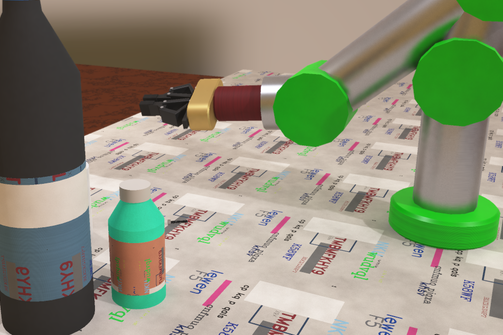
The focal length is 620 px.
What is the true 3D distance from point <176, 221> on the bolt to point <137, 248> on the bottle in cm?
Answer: 20.8 cm
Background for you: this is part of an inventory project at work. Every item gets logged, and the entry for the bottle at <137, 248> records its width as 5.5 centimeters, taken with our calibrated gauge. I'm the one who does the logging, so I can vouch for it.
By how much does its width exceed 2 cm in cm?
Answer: 3.5 cm
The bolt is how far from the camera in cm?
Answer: 82.4 cm
